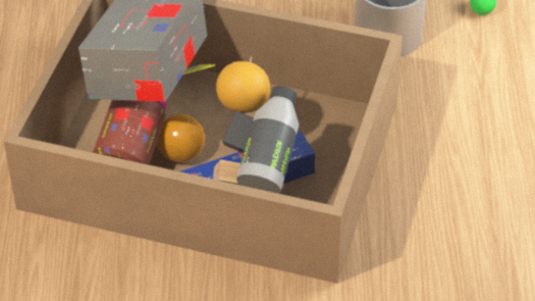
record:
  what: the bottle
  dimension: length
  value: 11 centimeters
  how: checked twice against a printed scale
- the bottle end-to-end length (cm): 11
